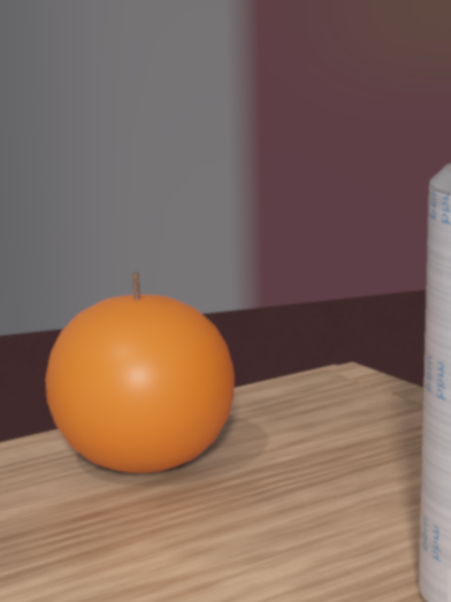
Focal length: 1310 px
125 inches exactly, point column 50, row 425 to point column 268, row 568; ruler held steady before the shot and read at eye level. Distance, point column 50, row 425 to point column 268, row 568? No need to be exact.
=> 125 inches
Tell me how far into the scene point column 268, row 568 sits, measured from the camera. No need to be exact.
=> around 15 inches
